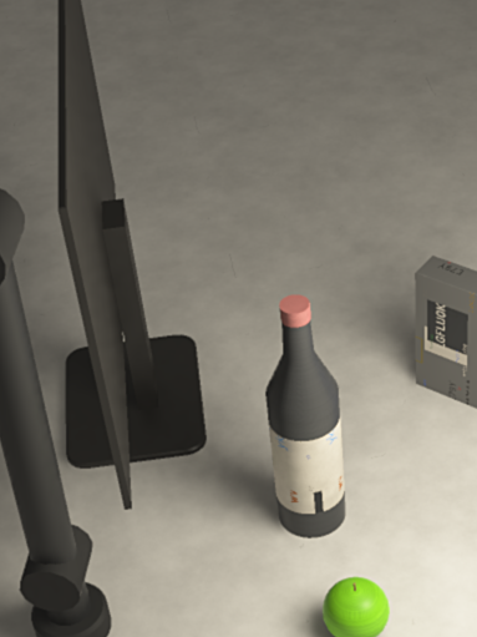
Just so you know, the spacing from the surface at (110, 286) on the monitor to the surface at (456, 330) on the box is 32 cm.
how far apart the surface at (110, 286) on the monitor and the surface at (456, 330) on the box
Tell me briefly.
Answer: Based on your figure, 32 cm.
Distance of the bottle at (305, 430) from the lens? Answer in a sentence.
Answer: It's 113 cm away.
